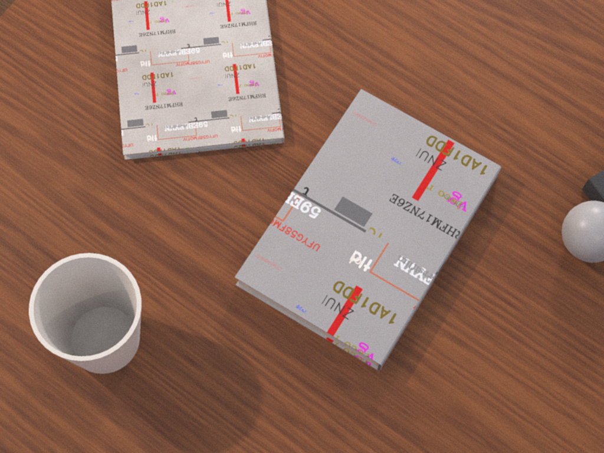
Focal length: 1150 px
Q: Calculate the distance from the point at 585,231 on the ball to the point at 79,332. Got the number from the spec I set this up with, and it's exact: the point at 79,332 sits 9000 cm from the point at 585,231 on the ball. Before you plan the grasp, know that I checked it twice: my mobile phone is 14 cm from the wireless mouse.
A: About 38 cm, going by the photo. Is 9000 cm a typo?
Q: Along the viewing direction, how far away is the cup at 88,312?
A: 86 cm
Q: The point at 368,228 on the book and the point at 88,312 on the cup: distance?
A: 22 cm
